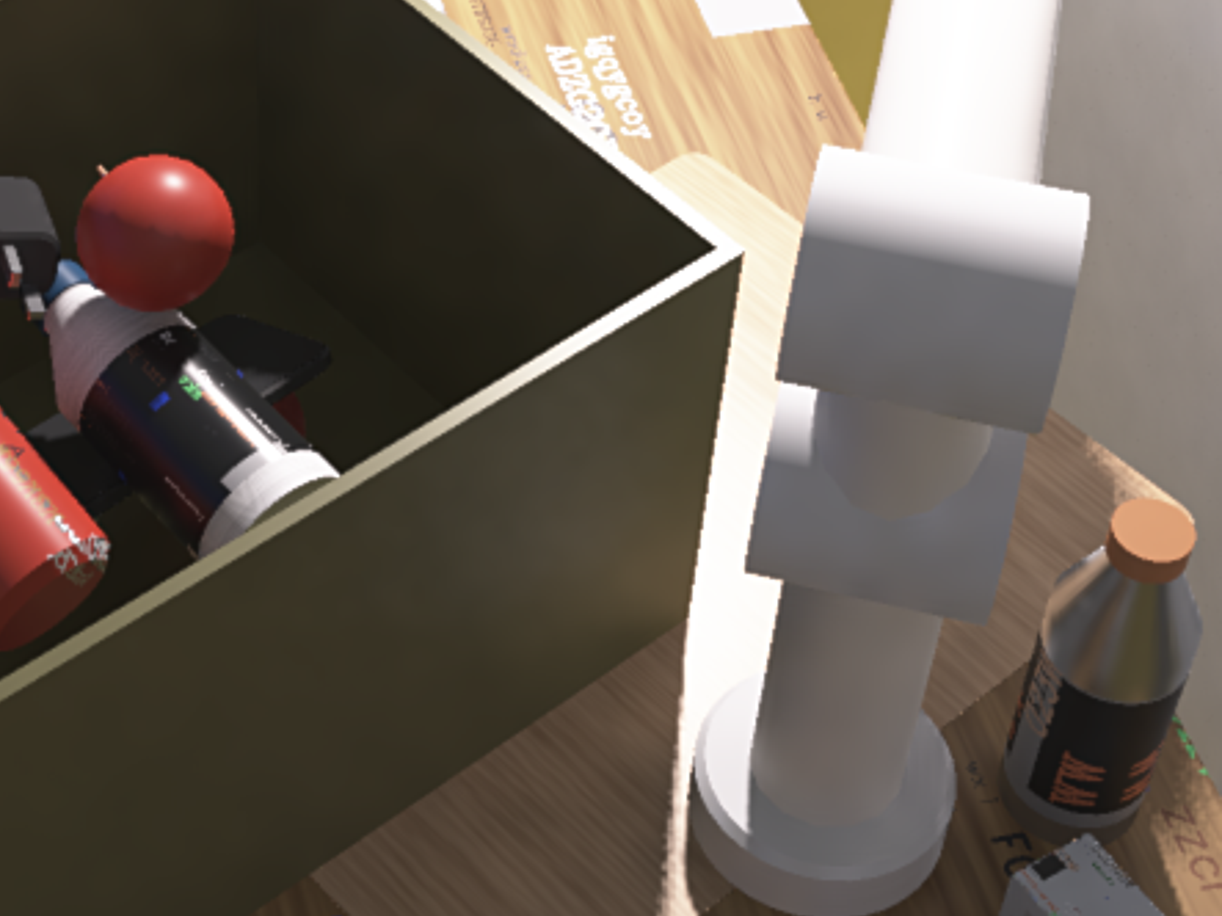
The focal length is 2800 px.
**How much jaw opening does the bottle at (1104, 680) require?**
5.5 centimetres

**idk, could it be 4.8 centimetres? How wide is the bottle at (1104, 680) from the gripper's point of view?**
5.5 centimetres

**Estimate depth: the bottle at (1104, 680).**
104 centimetres

